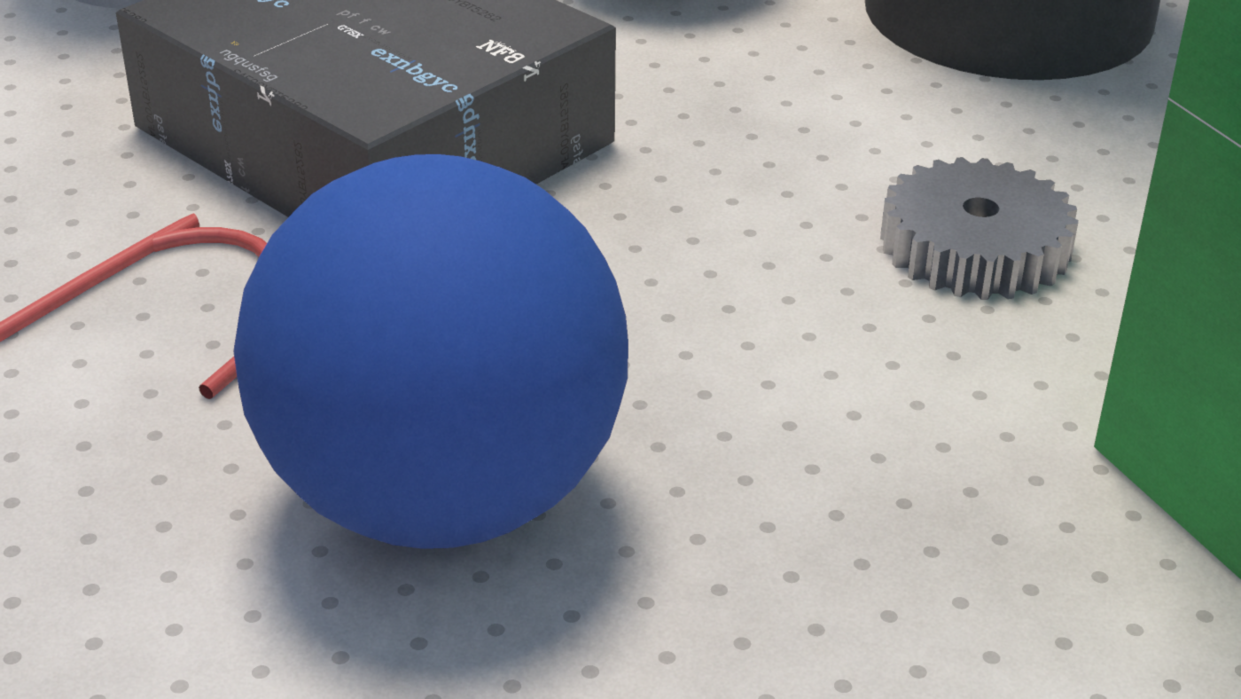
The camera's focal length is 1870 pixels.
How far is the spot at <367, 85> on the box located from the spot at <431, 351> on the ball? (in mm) 127 millimetres
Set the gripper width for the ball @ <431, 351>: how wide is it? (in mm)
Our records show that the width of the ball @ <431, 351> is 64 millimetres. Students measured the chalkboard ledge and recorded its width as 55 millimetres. 64 millimetres
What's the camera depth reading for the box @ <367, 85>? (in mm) 395 millimetres
